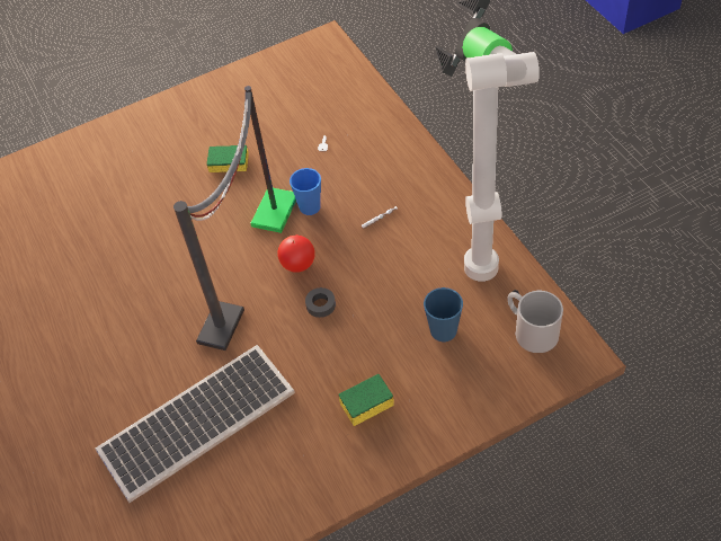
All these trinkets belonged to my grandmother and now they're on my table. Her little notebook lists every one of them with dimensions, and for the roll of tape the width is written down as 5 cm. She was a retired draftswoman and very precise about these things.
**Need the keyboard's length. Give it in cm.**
30 cm

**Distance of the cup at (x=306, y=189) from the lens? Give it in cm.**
183 cm

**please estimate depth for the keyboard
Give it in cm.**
157 cm

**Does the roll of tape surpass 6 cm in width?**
No

